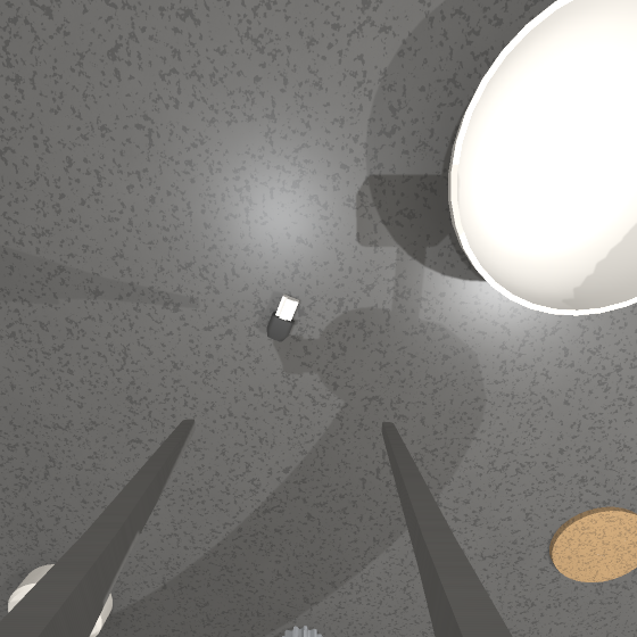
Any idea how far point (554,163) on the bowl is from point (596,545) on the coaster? 330 mm
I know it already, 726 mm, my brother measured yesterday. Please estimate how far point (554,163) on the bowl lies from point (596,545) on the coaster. 726 mm
